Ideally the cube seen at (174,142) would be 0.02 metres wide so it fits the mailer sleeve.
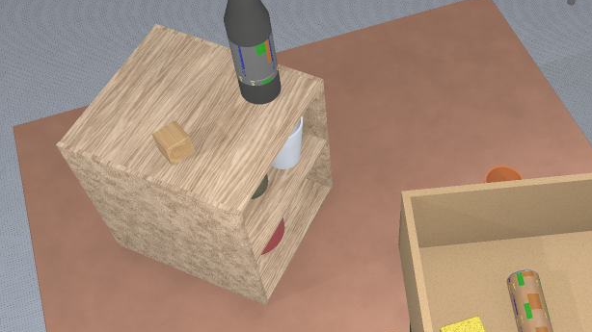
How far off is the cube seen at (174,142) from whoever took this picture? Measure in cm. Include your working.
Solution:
Real size ~ 4.1 cm
Edge pixels: (160, 151), (187, 135)
Apparent size = sqrt((187 - 160)**2 + (151 - 135)**2) = 31 px
Focal length ~ 710 px
Depth = focal length * real size / apparent size = 710 * 4.1 / 31 = 93.9 cm
